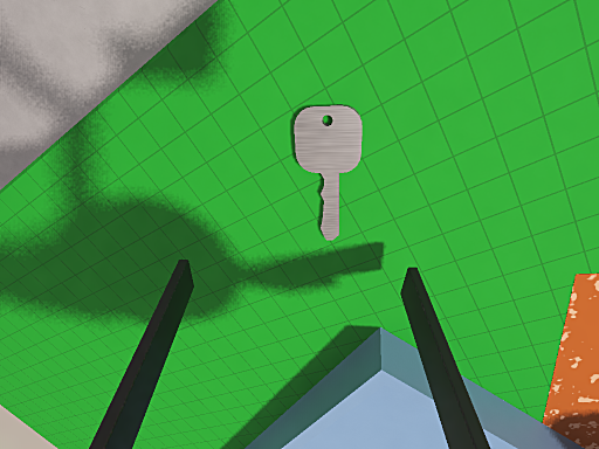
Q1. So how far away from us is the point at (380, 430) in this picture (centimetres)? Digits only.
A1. 20.5

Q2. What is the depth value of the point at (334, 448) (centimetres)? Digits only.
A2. 22.4

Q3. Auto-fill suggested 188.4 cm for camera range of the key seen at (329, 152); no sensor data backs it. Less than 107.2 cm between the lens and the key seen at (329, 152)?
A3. Yep.

